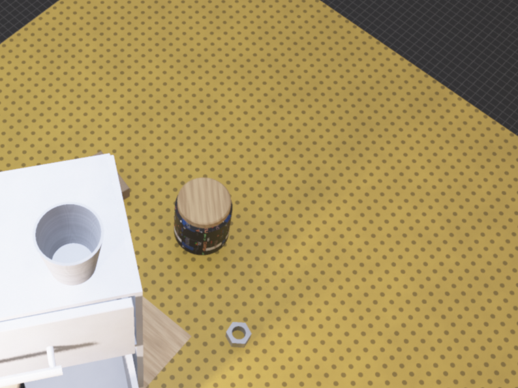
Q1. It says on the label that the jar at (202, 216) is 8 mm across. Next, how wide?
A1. Roughly 8 cm. The 8 mm figure must have the wrong number or unit.

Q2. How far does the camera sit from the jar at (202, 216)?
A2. 141 cm.

